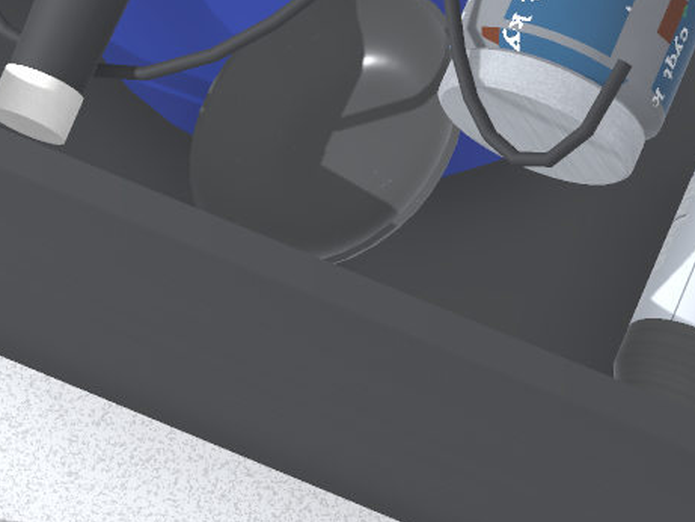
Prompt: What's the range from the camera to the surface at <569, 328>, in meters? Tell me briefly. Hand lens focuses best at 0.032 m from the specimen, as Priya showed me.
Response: Around 1.5 m.

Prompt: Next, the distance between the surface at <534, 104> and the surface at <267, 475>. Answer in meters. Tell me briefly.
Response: Around 0.2 m, point to point.

